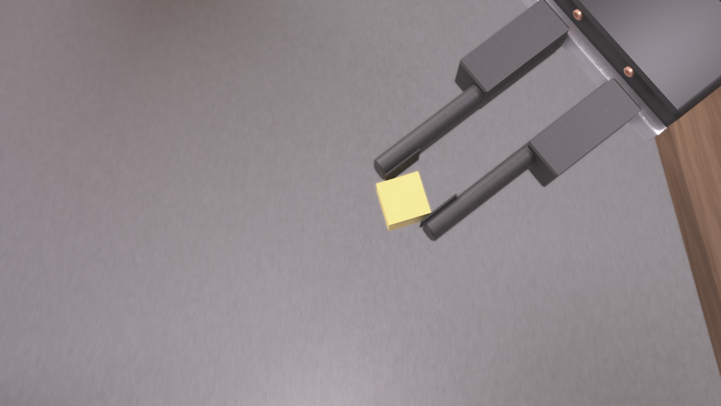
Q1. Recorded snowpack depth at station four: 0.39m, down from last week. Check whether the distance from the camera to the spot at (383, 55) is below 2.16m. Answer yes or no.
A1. yes

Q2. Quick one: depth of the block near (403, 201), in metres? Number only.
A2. 0.304

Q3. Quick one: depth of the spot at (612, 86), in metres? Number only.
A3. 0.306

